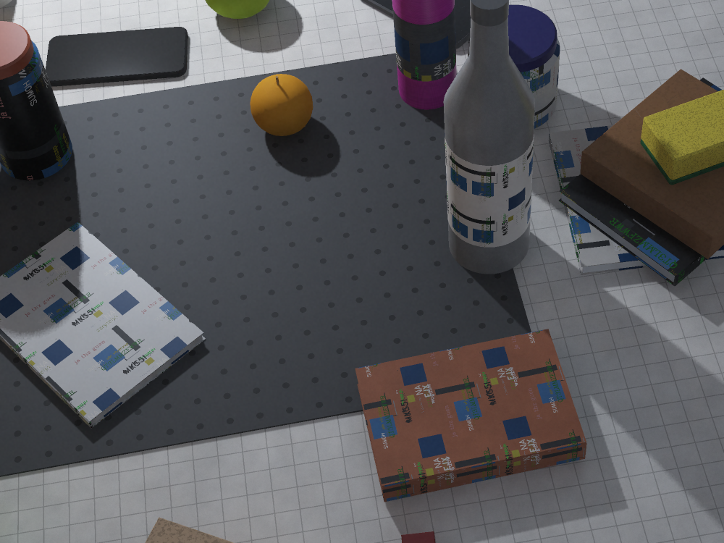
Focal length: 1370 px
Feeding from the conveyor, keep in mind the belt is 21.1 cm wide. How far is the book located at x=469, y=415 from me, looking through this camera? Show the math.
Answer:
Actual span ≈ 17.2 cm
Endpoints: (369, 435), (569, 392)
Apparent span = √((569 - 369)² + (435 - 392)²) = 205 px
Depth = focal length × actual span / apparent span = 1370 × 17.2 / 205 = 114.9 cm
